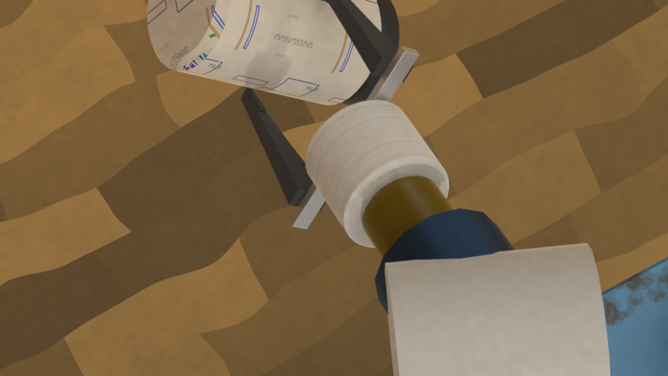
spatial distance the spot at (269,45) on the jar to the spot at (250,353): 0.89 metres
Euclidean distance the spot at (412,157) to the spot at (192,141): 0.98 metres
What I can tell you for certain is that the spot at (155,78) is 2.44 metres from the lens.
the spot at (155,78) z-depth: 2.44 metres
